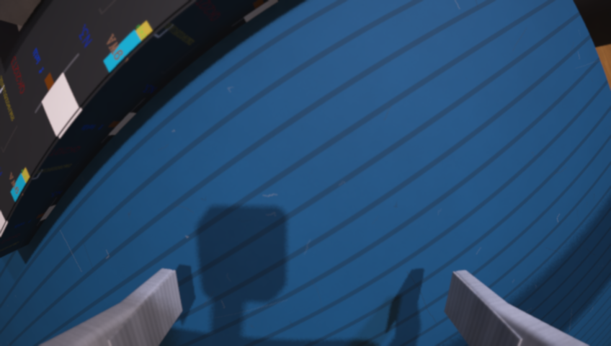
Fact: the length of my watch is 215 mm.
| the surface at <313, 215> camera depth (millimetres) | 113 |
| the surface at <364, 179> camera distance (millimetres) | 111 |
